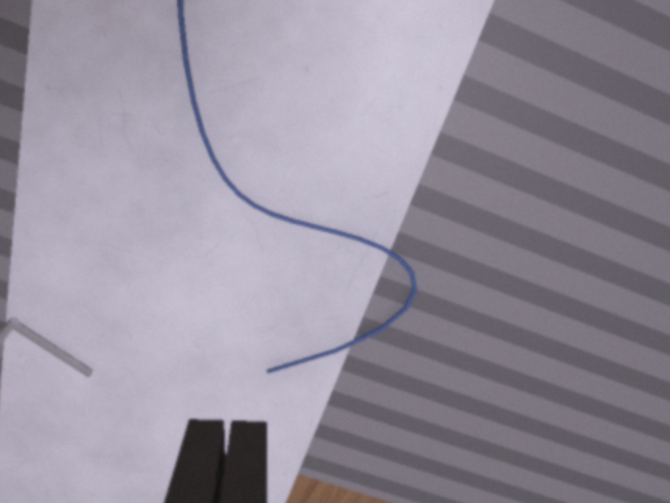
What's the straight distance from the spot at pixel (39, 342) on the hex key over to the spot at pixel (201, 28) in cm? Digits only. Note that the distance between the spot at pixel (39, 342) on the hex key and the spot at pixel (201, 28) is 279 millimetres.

27.9

